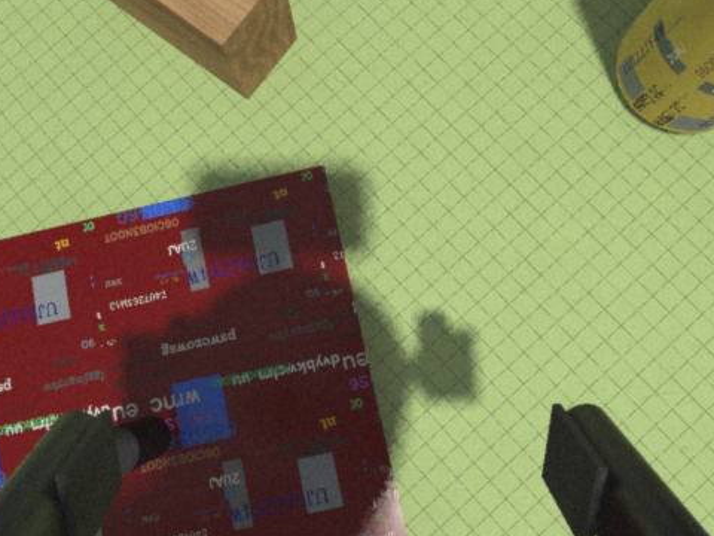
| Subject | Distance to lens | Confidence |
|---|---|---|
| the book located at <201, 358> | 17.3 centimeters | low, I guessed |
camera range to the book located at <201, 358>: 19.4 centimeters.
